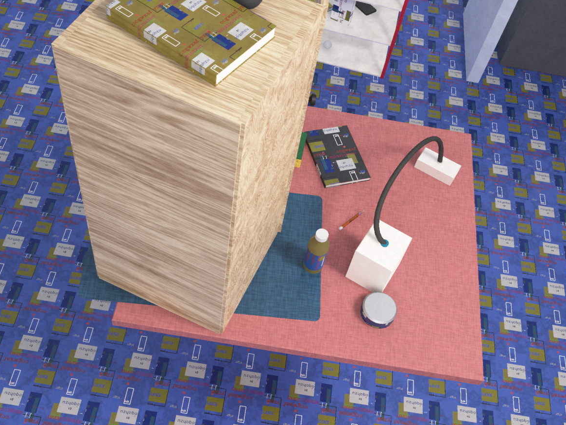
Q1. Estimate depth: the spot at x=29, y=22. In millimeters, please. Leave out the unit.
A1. 3327

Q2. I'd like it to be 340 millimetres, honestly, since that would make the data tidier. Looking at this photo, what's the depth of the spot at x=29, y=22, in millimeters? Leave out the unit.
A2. 3327

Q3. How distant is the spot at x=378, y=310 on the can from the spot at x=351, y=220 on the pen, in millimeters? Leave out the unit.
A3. 279

